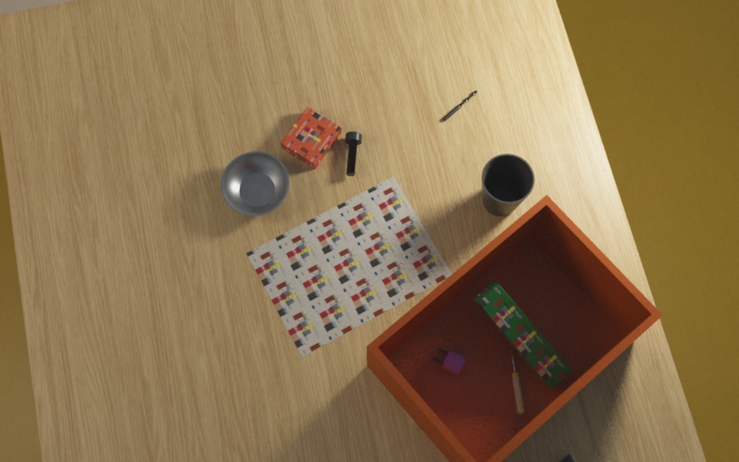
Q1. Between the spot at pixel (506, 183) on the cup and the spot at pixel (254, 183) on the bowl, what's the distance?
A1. 0.45m.

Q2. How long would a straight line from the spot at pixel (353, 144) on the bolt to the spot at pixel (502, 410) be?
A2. 0.53m.

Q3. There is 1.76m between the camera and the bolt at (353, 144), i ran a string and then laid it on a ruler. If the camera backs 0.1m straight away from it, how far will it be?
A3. 1.86m.

